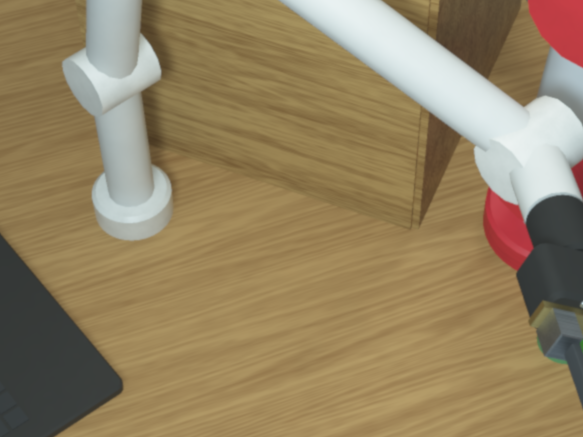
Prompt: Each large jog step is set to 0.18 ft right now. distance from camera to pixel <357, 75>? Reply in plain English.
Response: Pixel <357, 75> sits about 4.1 ft away.

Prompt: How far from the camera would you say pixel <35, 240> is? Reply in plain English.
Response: Close to 4.5 ft.

